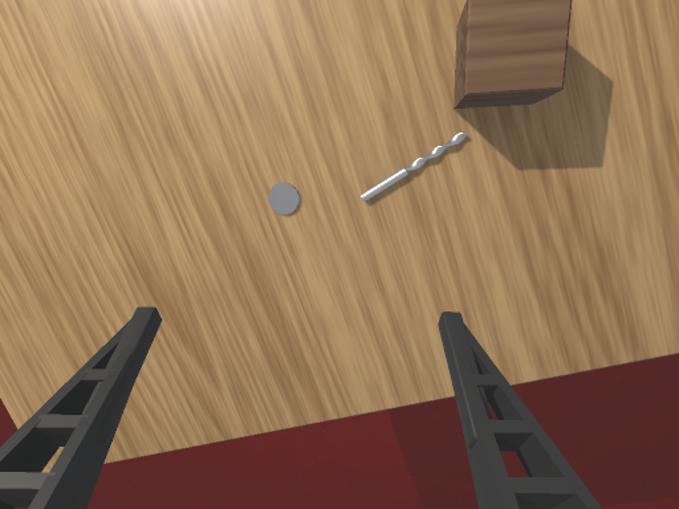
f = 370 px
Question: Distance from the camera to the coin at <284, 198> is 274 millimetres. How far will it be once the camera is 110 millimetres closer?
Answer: That would be 164 millimetres.

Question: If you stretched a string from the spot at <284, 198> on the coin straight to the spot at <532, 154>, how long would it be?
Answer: 172 millimetres

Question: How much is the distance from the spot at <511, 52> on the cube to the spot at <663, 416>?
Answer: I get 1712 millimetres.

